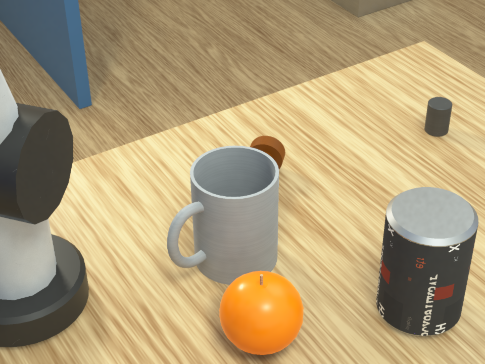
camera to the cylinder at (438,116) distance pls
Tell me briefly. It's 99.8 cm away.
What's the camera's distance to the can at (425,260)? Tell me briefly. I'd say 72.2 cm.
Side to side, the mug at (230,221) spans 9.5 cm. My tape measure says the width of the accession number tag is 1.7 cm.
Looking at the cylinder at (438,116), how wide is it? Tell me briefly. 2.6 cm wide.
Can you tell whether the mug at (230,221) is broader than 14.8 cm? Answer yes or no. no
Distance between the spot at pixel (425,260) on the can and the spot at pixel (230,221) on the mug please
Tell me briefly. I get 17.3 cm.
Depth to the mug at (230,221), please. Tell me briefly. It's 79.9 cm away.
